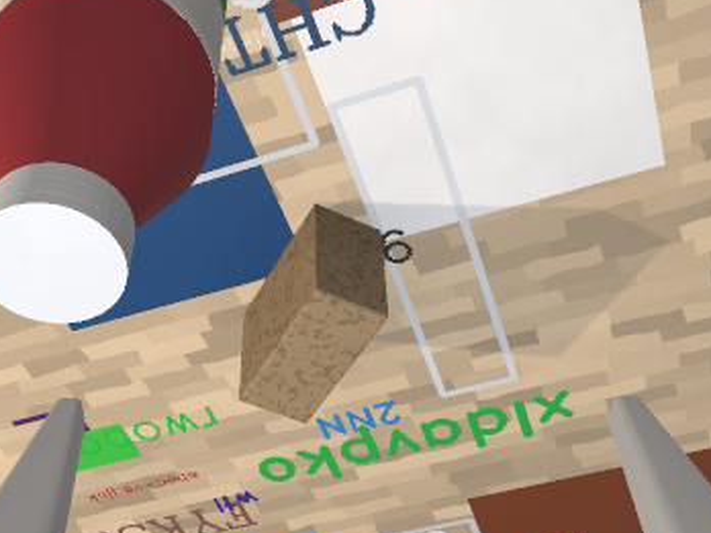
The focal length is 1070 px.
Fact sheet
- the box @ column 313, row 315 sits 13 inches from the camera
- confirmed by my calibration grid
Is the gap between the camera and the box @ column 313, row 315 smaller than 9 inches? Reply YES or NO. NO.
